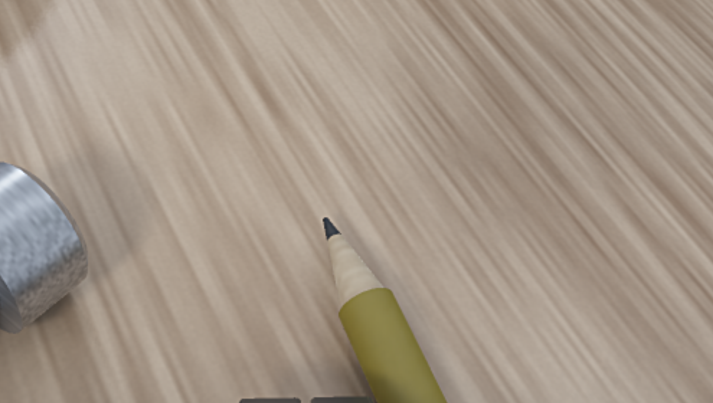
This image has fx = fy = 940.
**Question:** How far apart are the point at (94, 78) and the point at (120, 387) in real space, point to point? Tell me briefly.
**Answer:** Straight line: 0.054 meters.

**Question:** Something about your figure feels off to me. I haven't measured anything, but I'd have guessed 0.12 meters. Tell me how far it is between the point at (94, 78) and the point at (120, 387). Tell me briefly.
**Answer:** Estimated: 0.054 meters.

